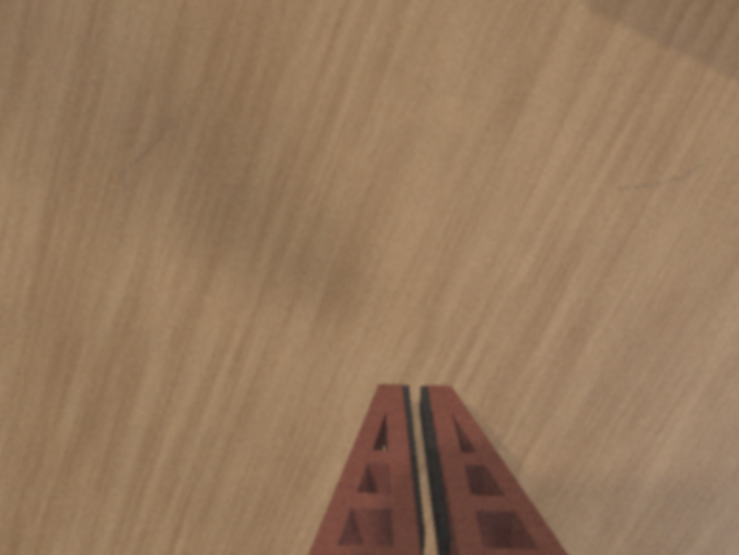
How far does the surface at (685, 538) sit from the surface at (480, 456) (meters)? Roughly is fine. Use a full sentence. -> The straight-line distance between the surface at (480, 456) and the surface at (685, 538) is 0.08 meters.
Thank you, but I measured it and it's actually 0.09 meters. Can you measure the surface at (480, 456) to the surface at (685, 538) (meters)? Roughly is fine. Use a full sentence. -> Measured point to point, the surface at (480, 456) and the surface at (685, 538) are 0.09 meters apart.
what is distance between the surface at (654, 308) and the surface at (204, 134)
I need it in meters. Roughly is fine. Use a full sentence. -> In the real scene, the surface at (654, 308) and the surface at (204, 134) are separated by 0.1 meters, point to point.
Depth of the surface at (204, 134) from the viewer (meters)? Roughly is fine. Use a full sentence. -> In camera coordinates, the surface at (204, 134) has a depth of 0.14 meters.
